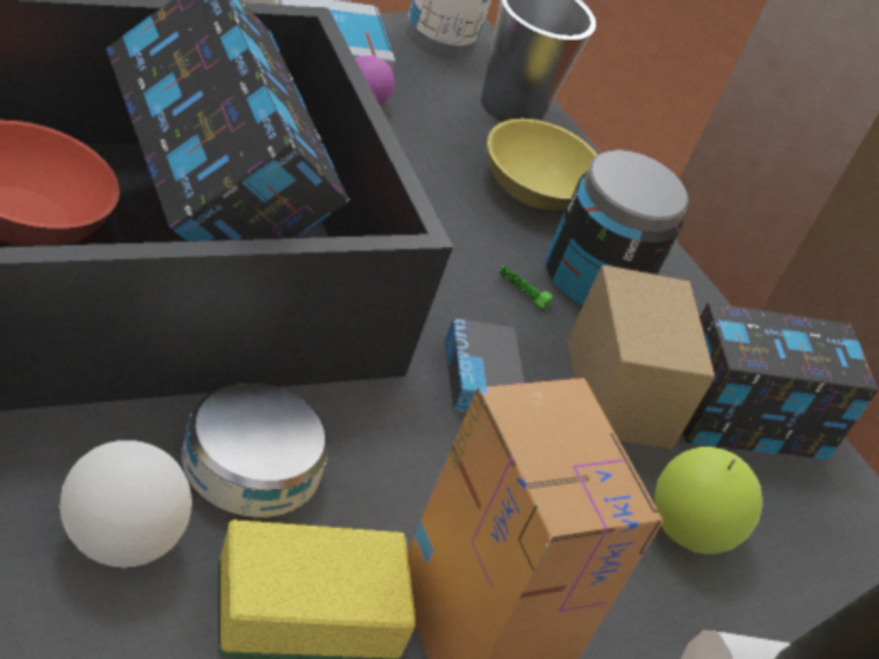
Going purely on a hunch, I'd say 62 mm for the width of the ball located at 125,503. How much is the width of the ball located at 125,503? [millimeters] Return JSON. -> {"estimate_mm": 67}
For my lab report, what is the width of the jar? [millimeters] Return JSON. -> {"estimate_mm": 83}
